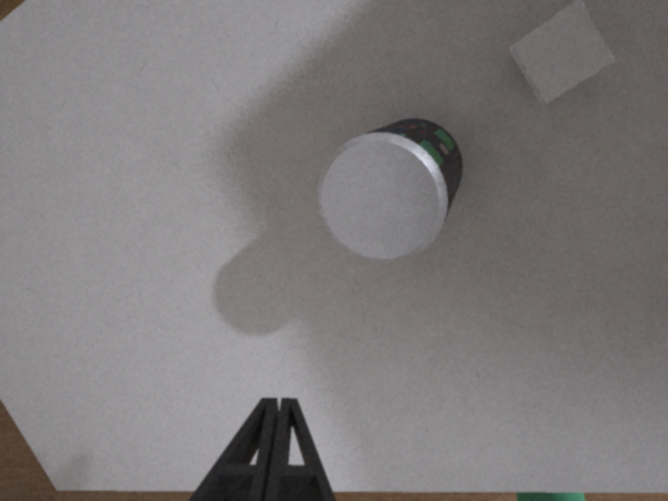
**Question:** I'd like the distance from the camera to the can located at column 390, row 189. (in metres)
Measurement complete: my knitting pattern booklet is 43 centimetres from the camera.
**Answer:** 0.233 m.

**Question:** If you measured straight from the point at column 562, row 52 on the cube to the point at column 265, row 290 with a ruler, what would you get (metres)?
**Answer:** 0.304 m.

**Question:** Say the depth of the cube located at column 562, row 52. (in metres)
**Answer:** 0.246 m.

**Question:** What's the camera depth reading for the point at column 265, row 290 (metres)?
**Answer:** 0.424 m.

